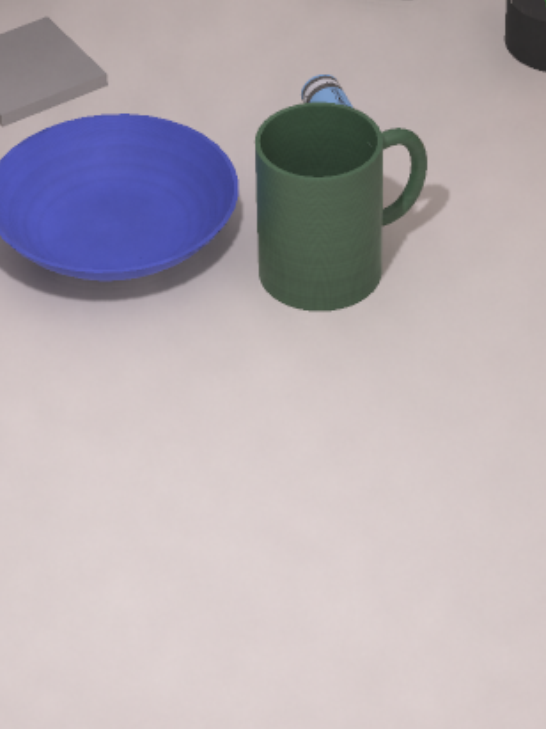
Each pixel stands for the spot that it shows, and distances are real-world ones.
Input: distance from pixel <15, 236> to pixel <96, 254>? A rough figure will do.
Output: Approximately 5cm.
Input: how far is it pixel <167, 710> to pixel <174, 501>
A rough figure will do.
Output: It comes to 15cm.
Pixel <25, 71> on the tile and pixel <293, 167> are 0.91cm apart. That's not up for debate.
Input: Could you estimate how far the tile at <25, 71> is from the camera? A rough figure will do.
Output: It's 185cm away.
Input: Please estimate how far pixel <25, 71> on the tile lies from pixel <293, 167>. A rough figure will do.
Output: About 24cm, going by the photo. Is 0.91cm a typo?
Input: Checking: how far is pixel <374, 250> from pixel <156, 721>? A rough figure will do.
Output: That's roughly 35cm.
